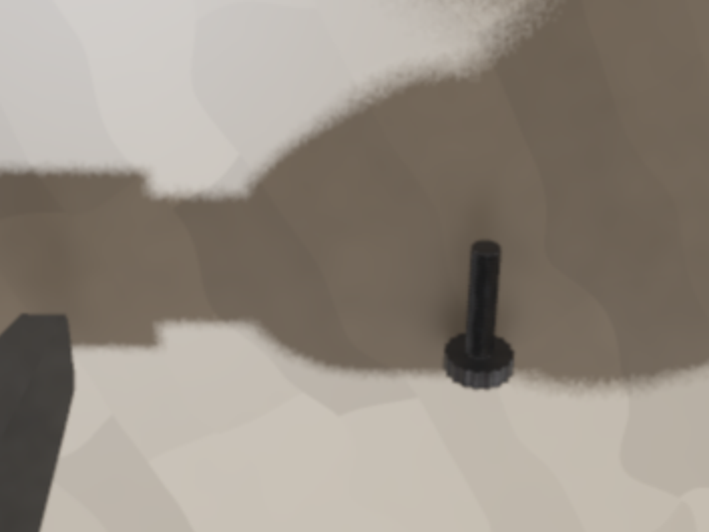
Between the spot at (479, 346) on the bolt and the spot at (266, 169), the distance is 3.7 centimetres.
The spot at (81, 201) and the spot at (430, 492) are 7.1 centimetres apart.
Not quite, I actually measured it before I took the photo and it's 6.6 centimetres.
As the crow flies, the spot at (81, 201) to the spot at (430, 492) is 6.6 centimetres.
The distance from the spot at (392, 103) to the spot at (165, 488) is 6.7 centimetres.
